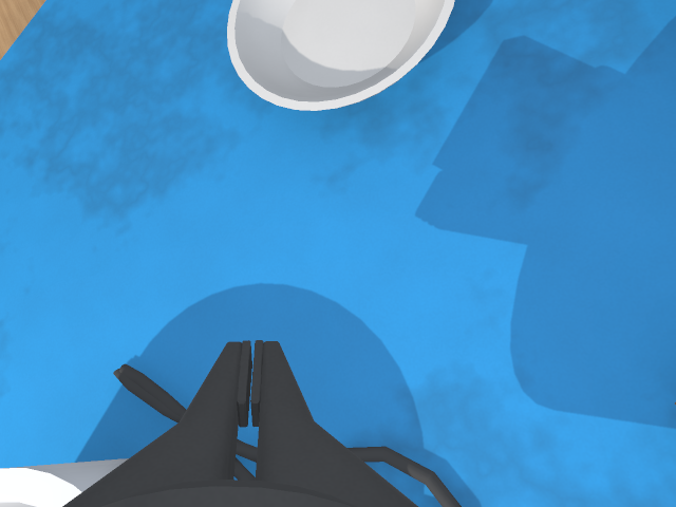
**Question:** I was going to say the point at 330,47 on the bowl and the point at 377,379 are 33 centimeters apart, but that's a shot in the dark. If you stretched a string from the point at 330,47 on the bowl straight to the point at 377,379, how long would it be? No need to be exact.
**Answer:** 11 centimeters

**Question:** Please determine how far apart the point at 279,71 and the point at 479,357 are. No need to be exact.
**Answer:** 11 centimeters

